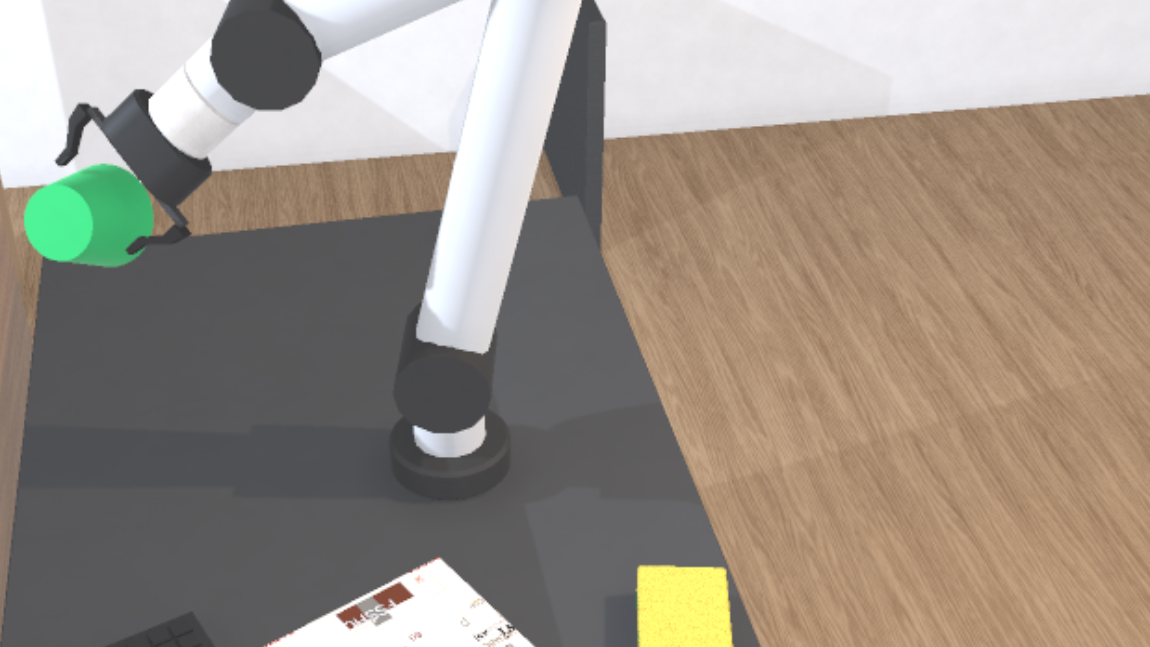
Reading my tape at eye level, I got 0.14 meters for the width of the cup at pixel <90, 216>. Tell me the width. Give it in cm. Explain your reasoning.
Real size ≈ 14.0 cm (as stated)
No estimate is needed, so the answer is 14.0 cm.
